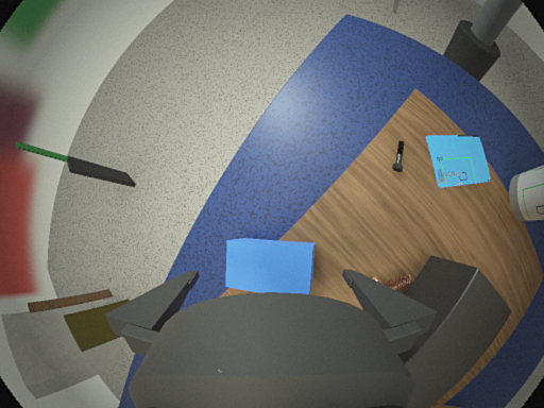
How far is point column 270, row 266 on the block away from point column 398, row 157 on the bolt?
roughly 146 millimeters
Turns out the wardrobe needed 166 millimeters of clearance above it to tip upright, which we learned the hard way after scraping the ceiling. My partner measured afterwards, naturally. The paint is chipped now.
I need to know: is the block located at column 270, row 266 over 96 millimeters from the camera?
yes
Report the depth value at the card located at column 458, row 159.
roughly 139 millimeters
